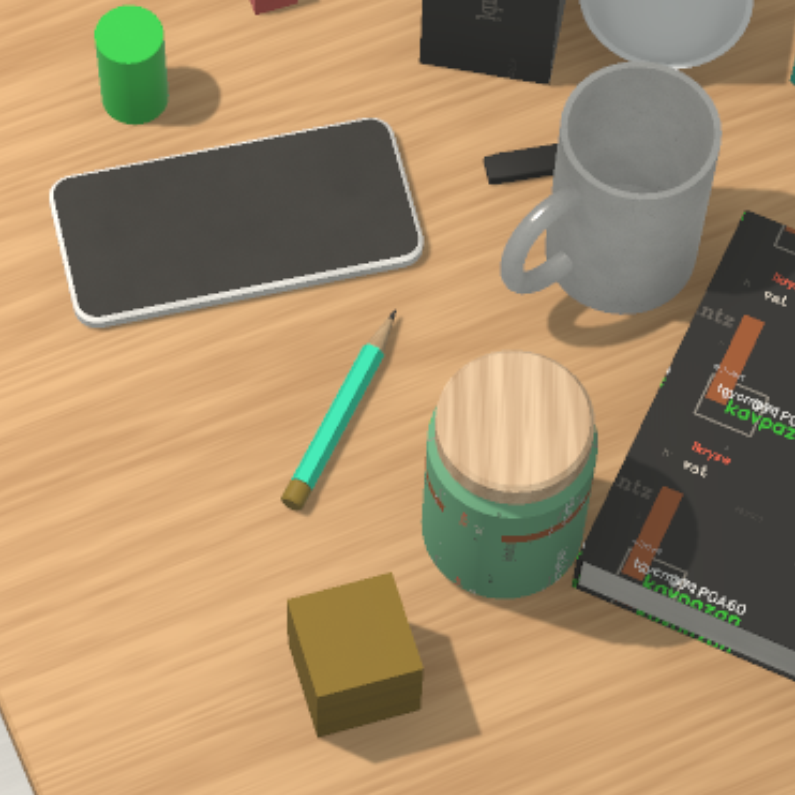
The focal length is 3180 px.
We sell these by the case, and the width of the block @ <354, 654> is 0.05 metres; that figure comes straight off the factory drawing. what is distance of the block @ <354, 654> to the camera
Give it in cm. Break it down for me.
Actual size ≈ 5.0 cm (from the question)
Edge pixels: (295, 670), (411, 639)
Size in the image = √((411 - 295)² + (670 - 639)²) = 120 px
Distance from the camera = focal length · actual size / size in the image = 3180 · 5.0 / 120 = 132.5 cm
